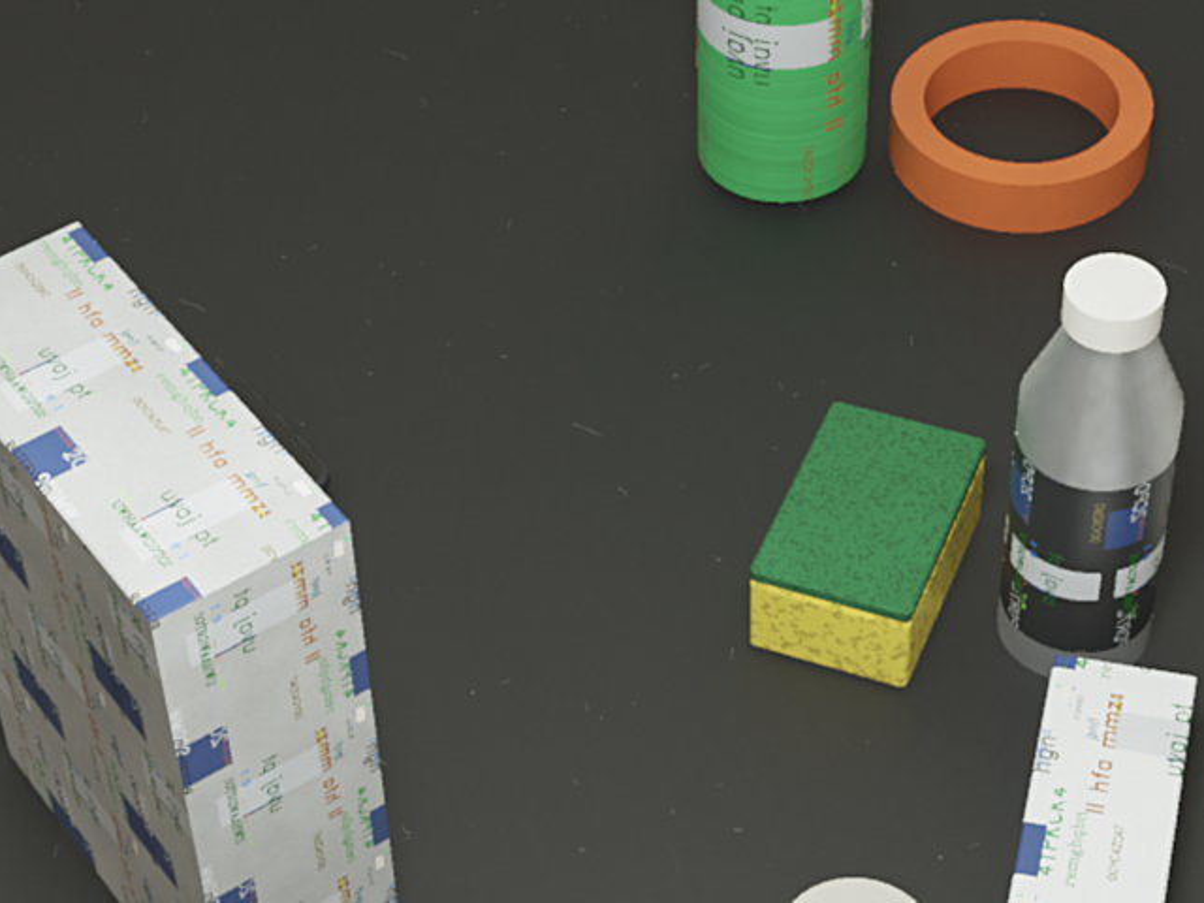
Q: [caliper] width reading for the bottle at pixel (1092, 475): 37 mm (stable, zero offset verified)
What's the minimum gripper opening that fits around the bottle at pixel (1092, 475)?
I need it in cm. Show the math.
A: True size ~ 3.7 cm (your figure)
So the width is 3.7 cm.
